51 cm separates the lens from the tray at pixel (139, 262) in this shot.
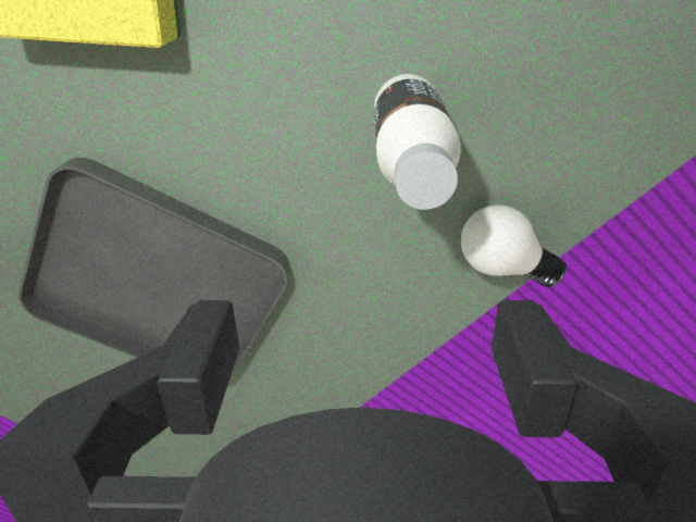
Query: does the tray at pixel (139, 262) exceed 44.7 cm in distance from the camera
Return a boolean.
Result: true
